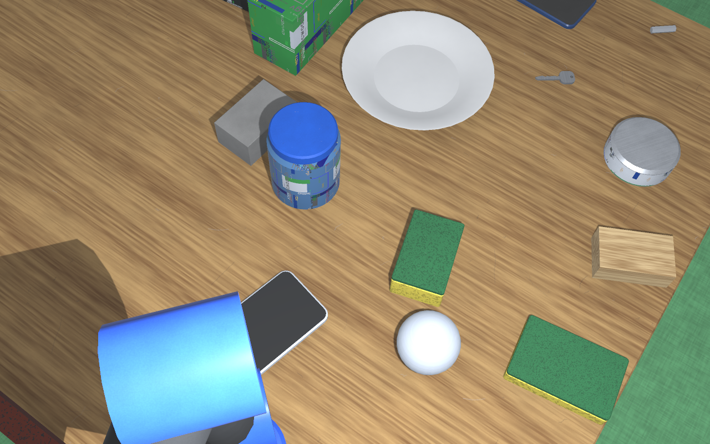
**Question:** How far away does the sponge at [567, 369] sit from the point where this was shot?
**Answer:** 78.4 centimetres.

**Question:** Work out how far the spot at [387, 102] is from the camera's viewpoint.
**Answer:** 96.9 centimetres.

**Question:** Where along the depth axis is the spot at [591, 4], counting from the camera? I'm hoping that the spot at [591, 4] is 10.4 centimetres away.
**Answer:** 105.8 centimetres.

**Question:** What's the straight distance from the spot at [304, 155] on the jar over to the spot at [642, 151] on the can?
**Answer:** 41.4 centimetres.

